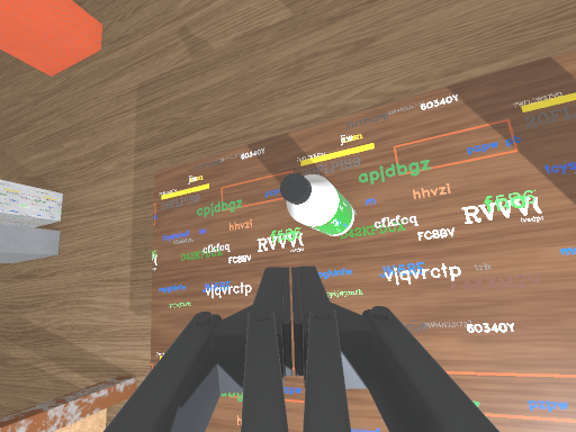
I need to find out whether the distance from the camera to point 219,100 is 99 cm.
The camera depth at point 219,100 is 147 cm.
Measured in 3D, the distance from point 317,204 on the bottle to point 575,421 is 35 cm.
